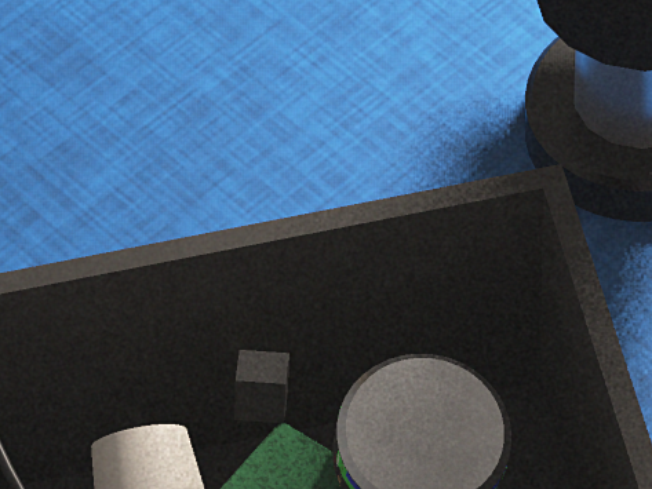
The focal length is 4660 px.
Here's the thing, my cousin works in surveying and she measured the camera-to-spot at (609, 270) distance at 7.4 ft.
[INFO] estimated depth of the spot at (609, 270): 7.4 ft
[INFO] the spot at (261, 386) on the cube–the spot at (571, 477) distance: 0.6 ft
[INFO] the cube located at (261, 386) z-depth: 6.8 ft
